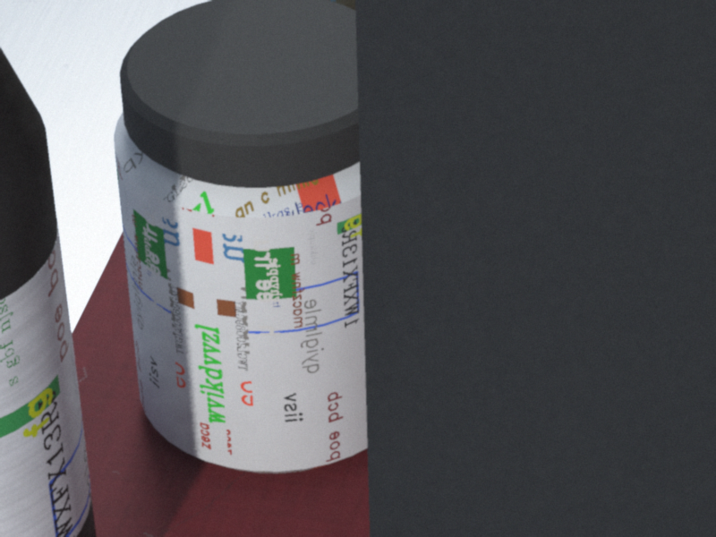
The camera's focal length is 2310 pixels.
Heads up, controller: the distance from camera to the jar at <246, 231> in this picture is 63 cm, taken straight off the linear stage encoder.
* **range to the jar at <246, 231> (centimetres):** 63
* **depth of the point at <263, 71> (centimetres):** 64
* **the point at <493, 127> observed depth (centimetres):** 37
